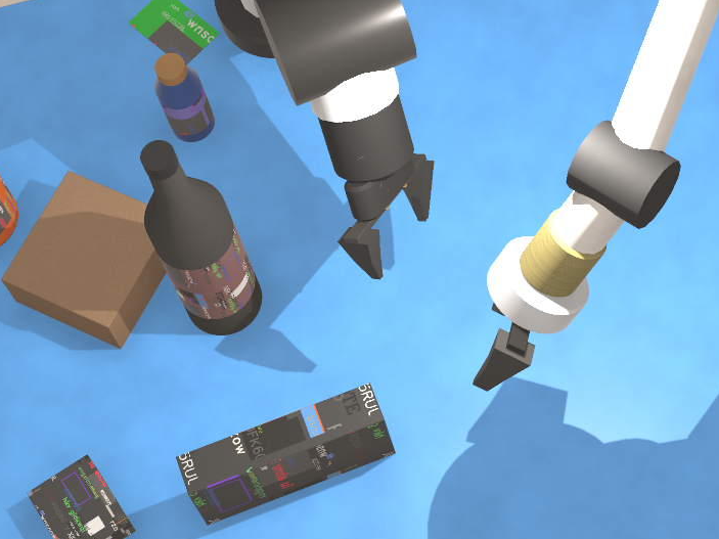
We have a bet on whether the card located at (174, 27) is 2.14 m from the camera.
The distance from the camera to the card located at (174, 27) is 2.19 m.
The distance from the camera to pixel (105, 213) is 2.04 m.
